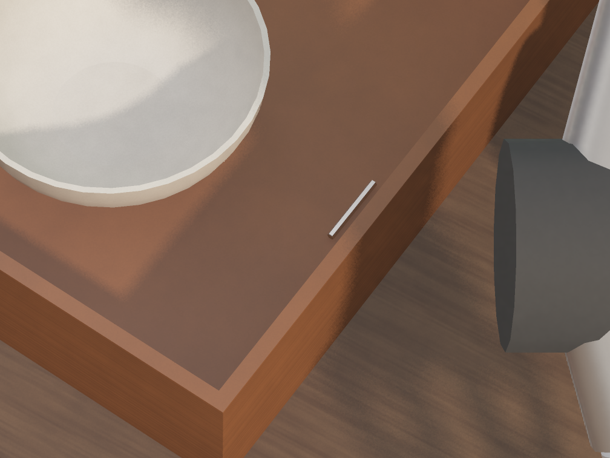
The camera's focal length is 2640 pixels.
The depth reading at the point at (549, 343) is 37.5 inches.
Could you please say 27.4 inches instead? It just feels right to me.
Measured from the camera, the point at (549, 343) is 37.5 inches away.
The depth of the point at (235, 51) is 51.1 inches.
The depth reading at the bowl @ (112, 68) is 51.8 inches.
